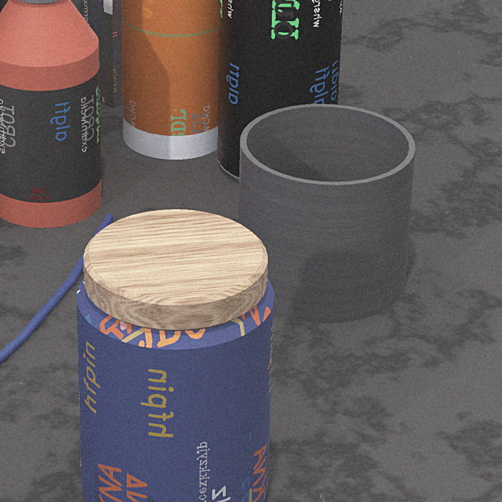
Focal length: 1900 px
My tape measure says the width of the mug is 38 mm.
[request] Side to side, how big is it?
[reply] 38 mm wide.
